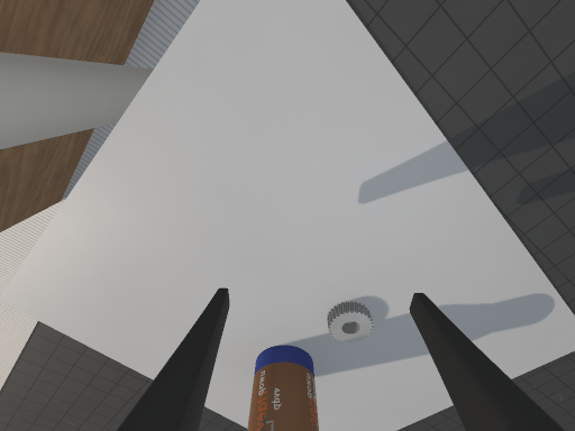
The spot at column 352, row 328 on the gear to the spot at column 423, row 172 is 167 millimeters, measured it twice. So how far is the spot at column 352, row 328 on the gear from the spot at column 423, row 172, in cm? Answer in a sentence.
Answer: Measured in 3D, the distance from the spot at column 352, row 328 on the gear to the spot at column 423, row 172 is 16.7 cm.
